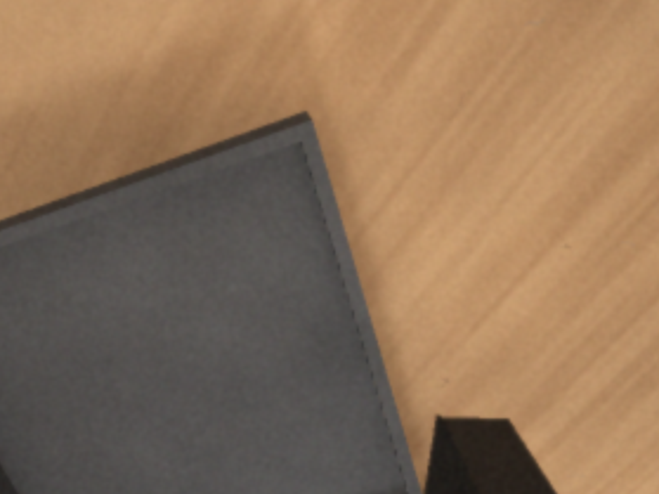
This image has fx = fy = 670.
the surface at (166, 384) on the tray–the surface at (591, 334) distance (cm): 10.2
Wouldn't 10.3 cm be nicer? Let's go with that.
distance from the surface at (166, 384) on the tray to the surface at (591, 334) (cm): 10.2
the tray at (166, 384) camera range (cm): 15.4
